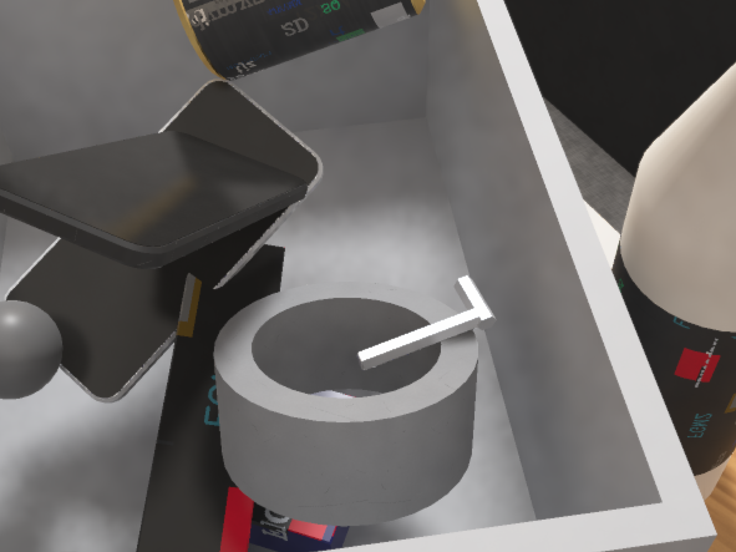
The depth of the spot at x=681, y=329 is 360 mm.
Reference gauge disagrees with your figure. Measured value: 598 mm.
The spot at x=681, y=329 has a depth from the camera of 598 mm.
